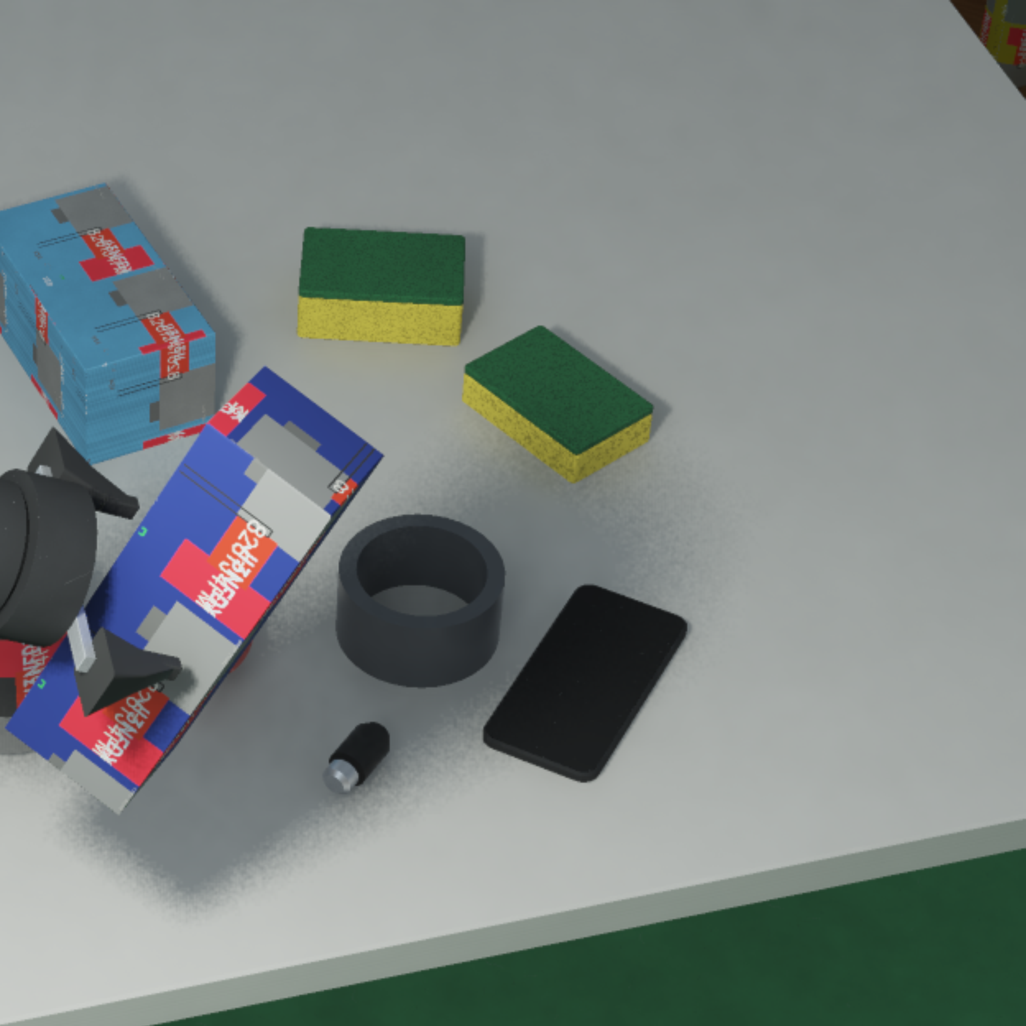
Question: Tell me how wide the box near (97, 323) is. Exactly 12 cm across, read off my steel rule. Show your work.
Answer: Physical size ≈ 12.0 cm (as stated)
There's nothing to calculate: the width is 12.0 cm.
